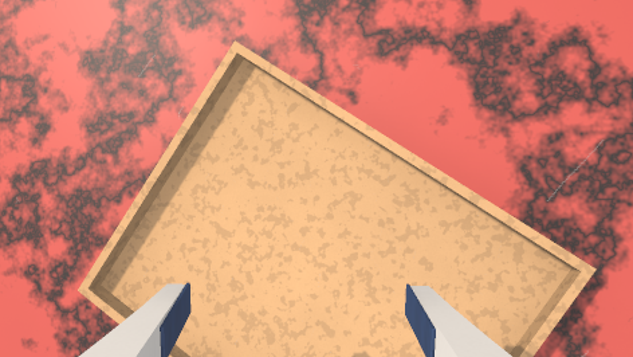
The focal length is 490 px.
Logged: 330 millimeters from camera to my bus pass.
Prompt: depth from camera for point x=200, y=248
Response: Approximately 218 millimeters

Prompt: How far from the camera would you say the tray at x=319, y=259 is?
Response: Approximately 210 millimeters

